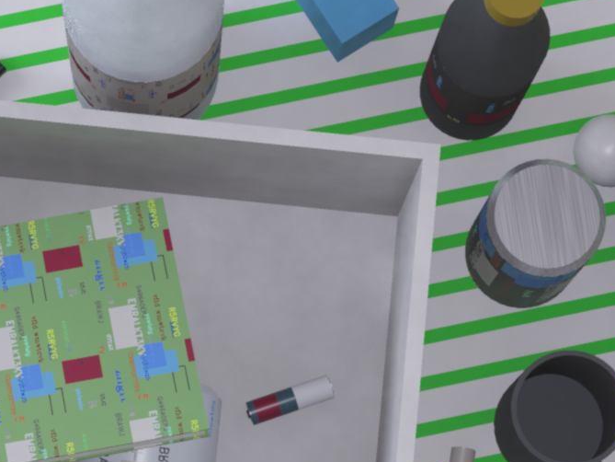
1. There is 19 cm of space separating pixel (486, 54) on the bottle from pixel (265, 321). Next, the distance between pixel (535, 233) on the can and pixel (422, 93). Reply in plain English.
Straight line: 13 cm.
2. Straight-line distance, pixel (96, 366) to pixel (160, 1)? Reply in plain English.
Straight line: 17 cm.
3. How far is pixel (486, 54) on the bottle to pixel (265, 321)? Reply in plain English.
It's 19 cm.
